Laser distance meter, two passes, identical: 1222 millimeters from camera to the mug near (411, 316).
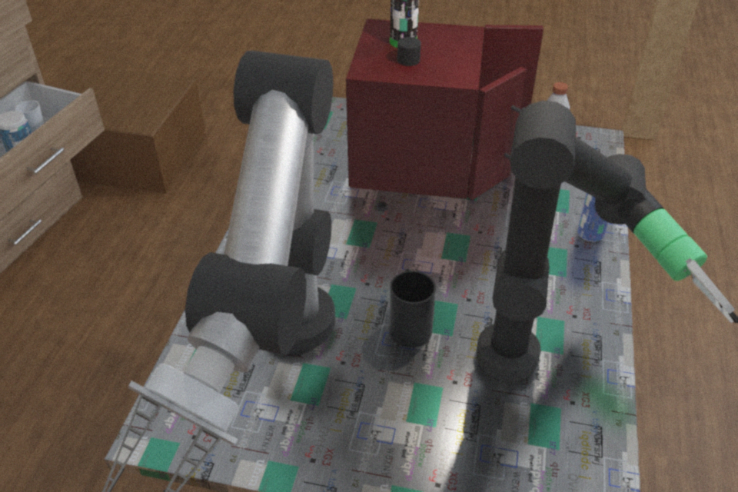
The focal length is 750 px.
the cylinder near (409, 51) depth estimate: 1431 millimeters
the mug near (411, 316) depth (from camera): 1222 millimeters
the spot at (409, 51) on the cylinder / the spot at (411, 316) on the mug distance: 527 millimeters
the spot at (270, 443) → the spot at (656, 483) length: 1082 millimeters
